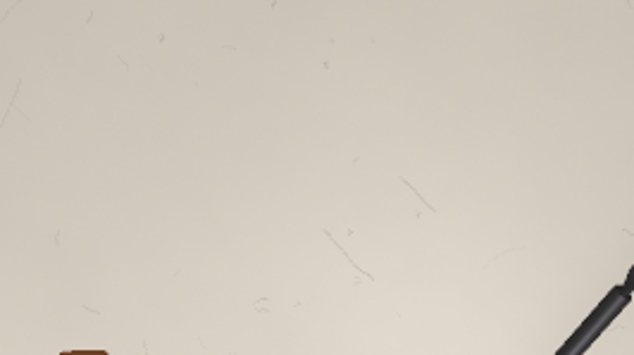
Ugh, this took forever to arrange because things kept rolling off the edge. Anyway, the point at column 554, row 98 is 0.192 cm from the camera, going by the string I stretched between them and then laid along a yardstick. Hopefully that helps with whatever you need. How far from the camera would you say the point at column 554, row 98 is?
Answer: Roughly 0.192 metres. The 0.192 cm figure must have the wrong number or unit.
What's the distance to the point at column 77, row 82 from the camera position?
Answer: approx. 0.232 metres
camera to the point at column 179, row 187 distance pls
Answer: approx. 0.233 metres
